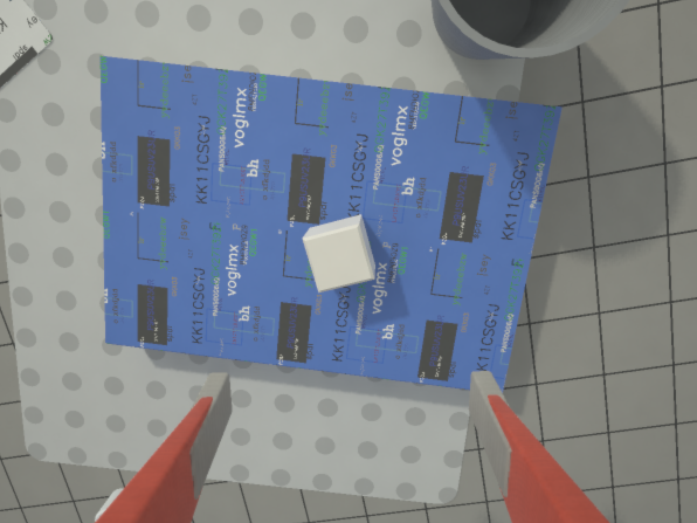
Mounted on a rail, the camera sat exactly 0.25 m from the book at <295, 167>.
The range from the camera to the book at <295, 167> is 0.25 m.
